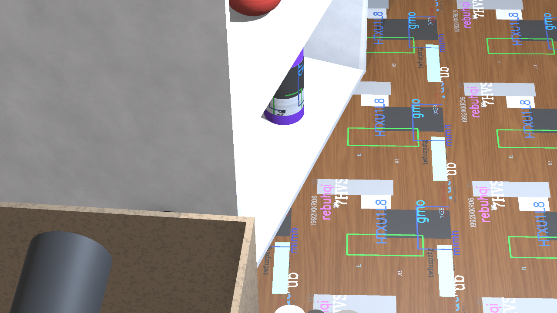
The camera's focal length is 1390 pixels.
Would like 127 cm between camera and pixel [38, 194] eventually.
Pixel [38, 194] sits 151 cm from the camera.
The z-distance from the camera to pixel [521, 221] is 157 cm.
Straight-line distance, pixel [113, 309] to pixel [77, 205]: 17 cm.
